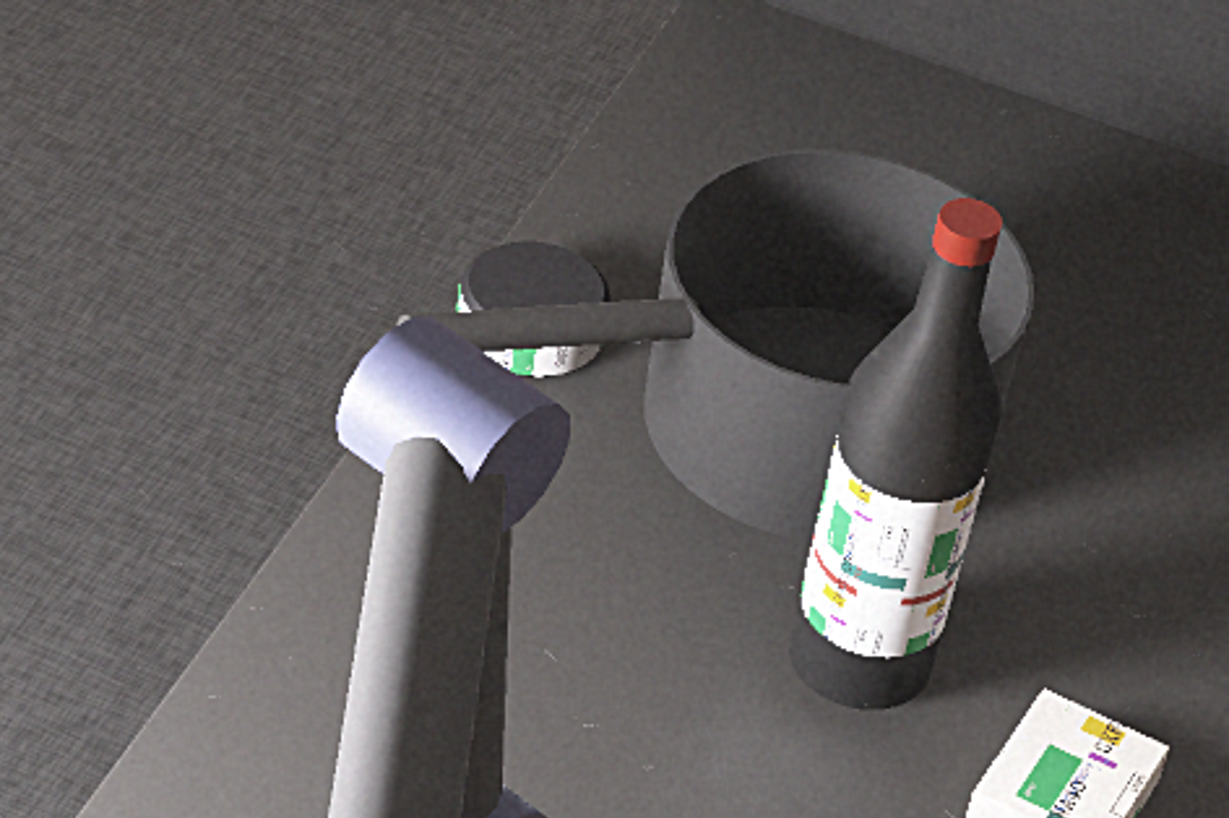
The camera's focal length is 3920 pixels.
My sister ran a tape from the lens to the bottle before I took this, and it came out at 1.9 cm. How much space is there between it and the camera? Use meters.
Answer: That 1.9 cm doesn't fit this picture. I'd estimate 1.9m.
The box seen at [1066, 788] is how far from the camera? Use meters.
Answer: 2m.
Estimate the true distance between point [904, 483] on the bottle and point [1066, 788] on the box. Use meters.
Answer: 0.2m.
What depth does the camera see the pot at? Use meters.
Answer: 2.3m.
